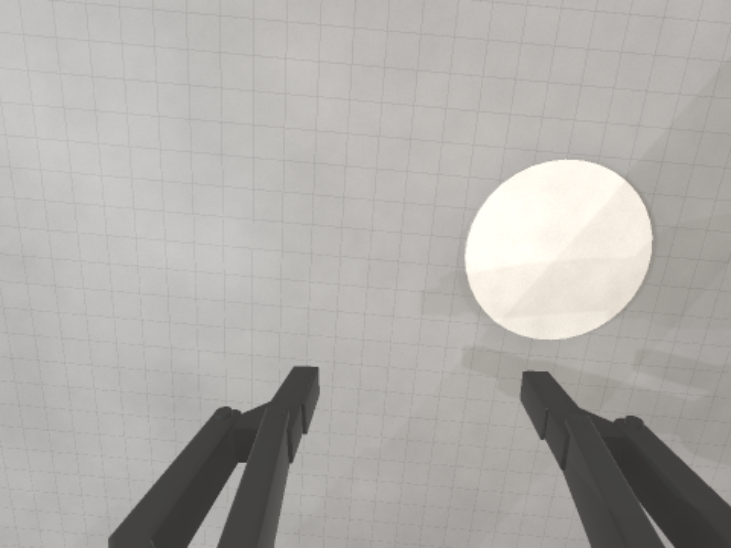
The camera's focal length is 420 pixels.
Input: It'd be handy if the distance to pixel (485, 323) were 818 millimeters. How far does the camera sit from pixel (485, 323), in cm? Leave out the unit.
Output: 21.3
